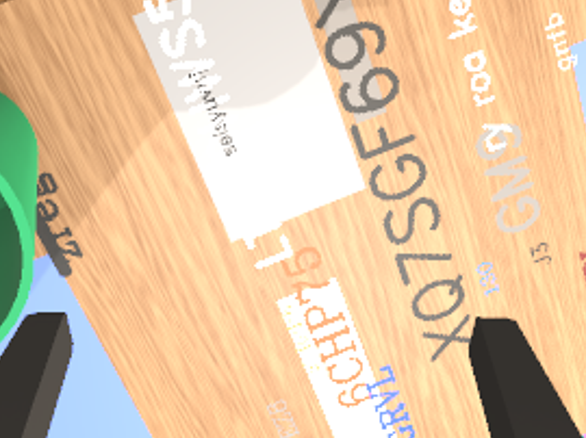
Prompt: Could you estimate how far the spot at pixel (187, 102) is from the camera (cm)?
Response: 26.6 cm

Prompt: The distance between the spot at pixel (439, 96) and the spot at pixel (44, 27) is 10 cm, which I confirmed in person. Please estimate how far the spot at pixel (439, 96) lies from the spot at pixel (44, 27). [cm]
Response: 10 cm

